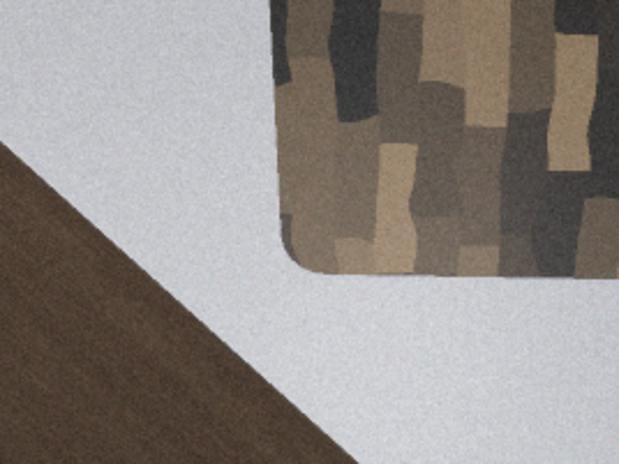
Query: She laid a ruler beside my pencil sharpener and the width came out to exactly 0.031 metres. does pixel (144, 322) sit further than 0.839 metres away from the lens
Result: yes
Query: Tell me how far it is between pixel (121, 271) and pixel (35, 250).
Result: about 0.099 metres
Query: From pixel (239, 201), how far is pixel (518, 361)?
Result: about 0.091 metres
